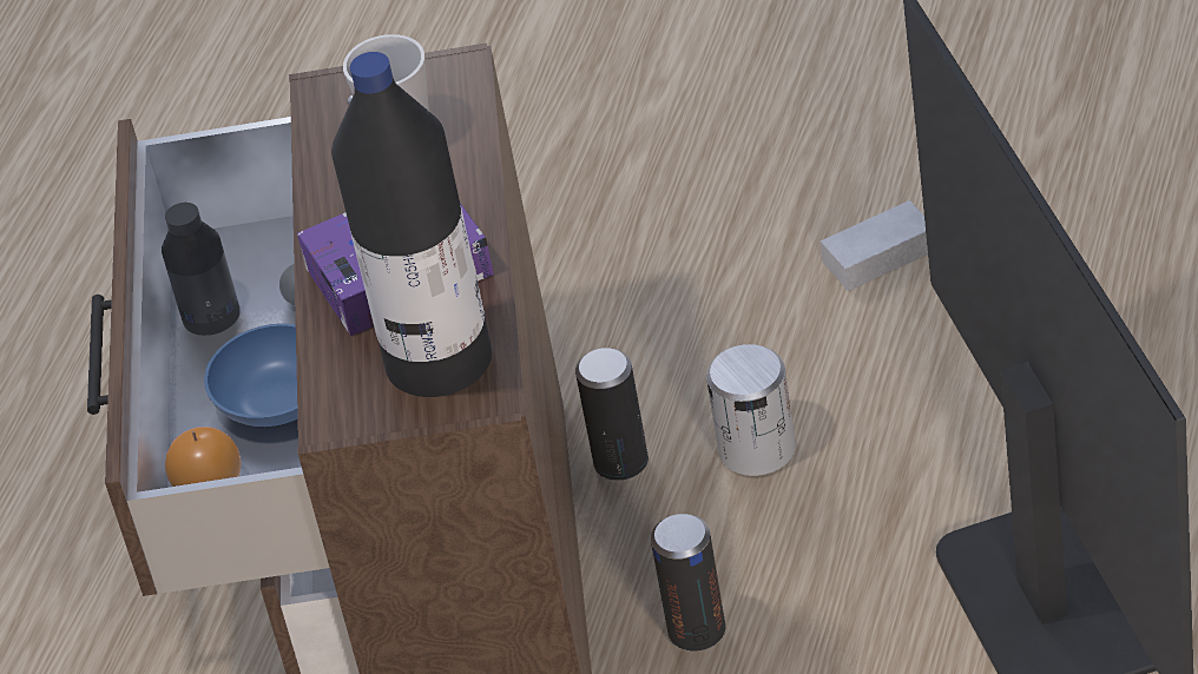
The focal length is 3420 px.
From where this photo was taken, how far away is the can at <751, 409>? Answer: 3.18 m
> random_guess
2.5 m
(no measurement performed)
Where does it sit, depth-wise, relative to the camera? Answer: 3.18 m
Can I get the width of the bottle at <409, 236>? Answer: 0.09 m
